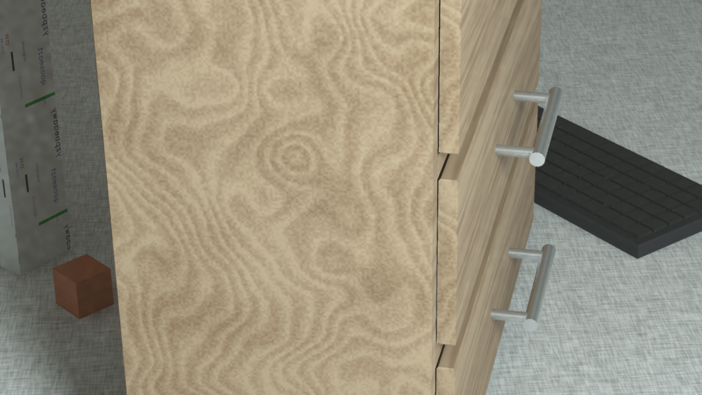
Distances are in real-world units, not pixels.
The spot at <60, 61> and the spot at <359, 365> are 90 centimeters apart.
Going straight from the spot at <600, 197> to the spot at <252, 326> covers 55 centimeters.
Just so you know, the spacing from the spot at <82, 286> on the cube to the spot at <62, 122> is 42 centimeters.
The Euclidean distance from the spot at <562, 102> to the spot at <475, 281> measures 71 centimeters.
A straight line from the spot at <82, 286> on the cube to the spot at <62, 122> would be 42 centimeters long.
